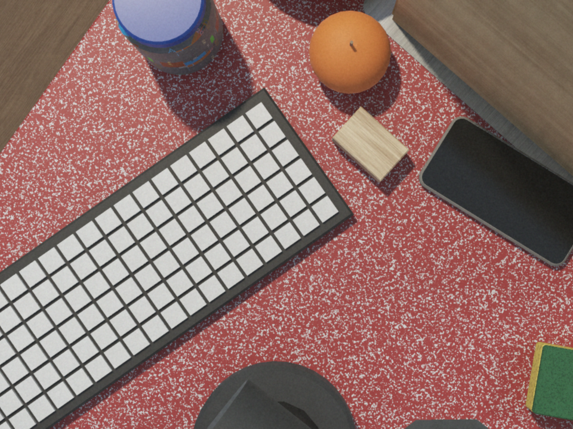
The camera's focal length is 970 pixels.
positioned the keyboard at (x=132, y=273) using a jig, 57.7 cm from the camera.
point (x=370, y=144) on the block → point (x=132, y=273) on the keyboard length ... 16 cm.
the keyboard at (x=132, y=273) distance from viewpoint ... 57.7 cm.
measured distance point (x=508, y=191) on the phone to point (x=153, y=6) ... 23.3 cm.
